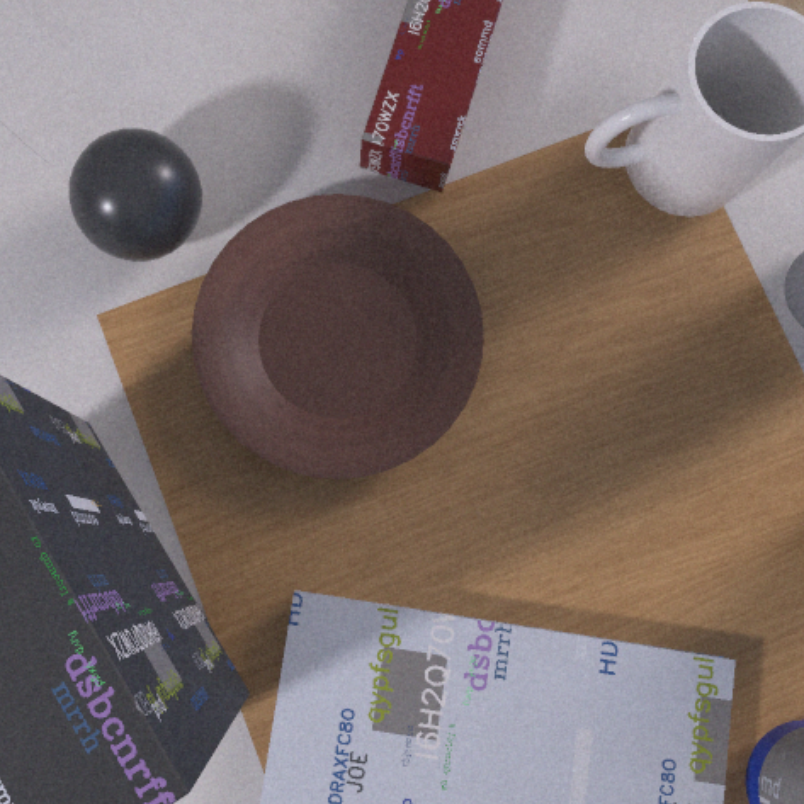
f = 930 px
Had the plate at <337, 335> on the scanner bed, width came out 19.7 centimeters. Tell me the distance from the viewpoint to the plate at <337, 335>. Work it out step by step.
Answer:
Real span = 19.7 cm (as stated)
Edges: (192, 336), (483, 336)
Span in pixels = 483 - 192 = 291 px
Depth = focal length * real span / span in pixels = 930 * 19.7 / 291 = 63.0 cm
